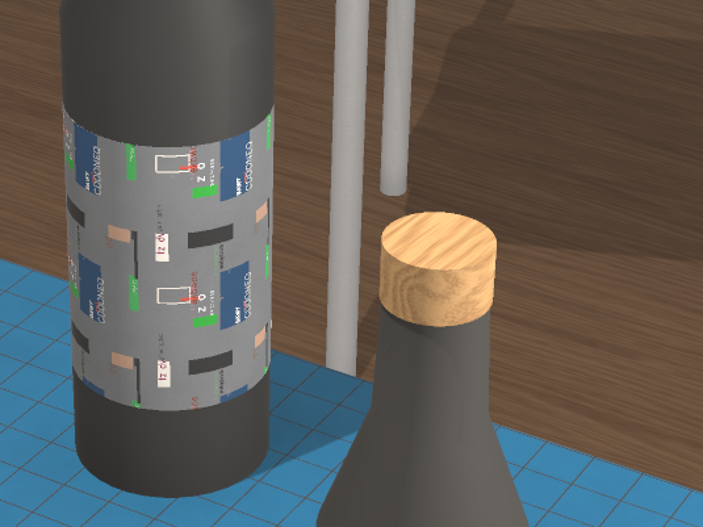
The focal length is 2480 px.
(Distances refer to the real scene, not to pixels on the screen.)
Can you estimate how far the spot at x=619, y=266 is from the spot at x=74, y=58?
168.2 centimetres
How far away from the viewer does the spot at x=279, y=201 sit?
259.7 centimetres
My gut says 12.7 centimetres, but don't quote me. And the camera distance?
259.7 centimetres
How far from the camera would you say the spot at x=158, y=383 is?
91.2 centimetres
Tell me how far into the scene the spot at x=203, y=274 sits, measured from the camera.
89.2 centimetres
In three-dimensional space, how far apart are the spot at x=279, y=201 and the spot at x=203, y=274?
170.7 centimetres
